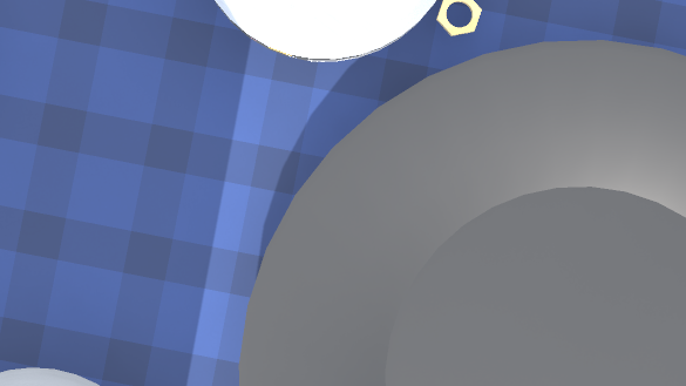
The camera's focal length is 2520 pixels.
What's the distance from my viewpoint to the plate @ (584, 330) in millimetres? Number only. 829
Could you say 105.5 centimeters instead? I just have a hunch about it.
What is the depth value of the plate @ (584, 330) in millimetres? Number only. 829
